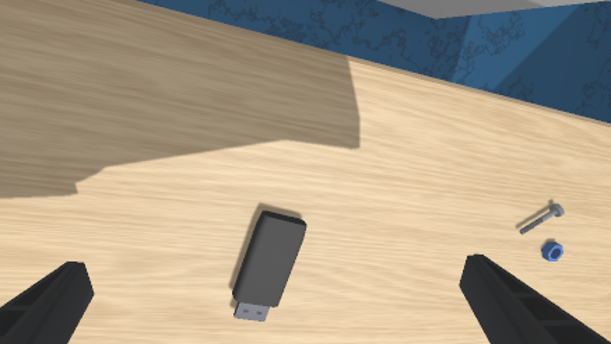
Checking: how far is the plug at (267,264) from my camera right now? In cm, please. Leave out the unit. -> 16.8
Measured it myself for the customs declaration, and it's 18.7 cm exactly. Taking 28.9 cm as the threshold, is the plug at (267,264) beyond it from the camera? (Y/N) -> N
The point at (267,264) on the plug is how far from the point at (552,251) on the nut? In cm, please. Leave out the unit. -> 18.5
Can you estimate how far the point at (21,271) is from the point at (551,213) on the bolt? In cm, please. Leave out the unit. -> 27
